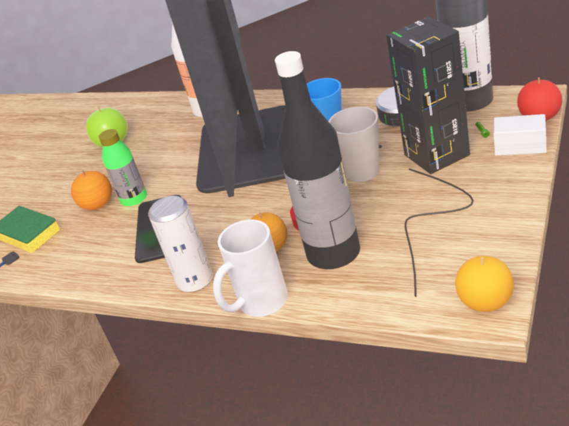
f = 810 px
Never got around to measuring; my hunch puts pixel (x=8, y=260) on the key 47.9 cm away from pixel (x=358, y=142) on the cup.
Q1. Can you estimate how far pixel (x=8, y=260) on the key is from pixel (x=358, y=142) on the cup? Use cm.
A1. 57.6 cm

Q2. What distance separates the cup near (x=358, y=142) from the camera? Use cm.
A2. 118.1 cm

